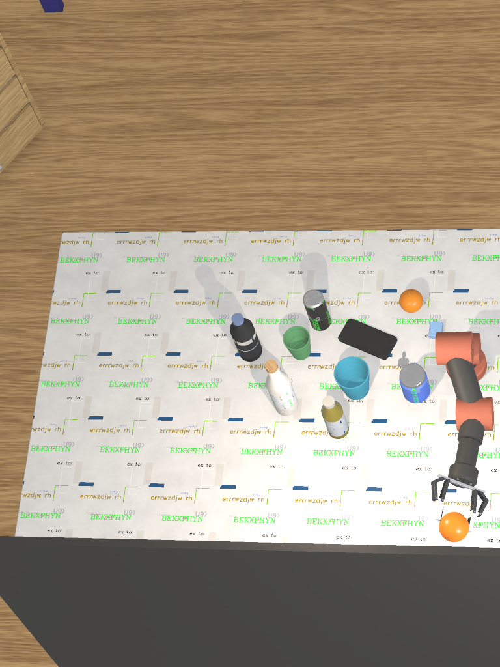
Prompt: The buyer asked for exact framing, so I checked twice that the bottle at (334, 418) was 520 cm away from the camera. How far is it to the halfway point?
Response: 260 cm

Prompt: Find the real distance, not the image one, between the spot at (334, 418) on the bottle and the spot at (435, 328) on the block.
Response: Approx. 38 cm

